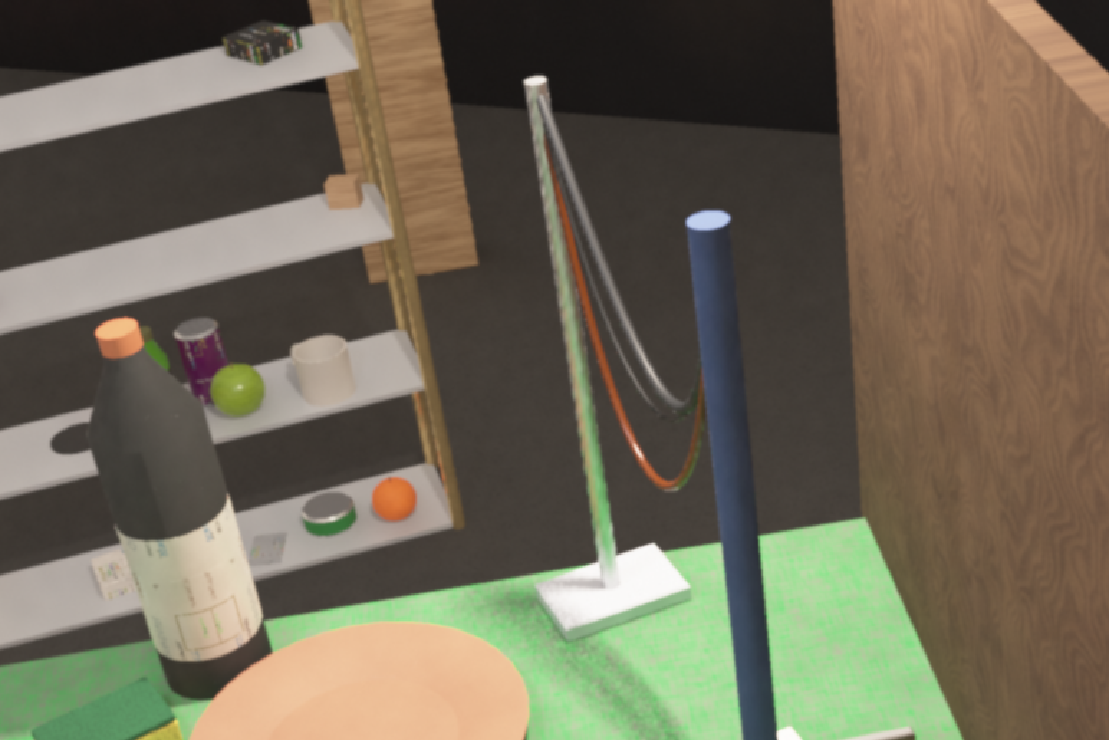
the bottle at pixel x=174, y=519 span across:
9 centimeters
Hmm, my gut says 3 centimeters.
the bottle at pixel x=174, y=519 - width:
9 centimeters
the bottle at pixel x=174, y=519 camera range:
136 centimeters
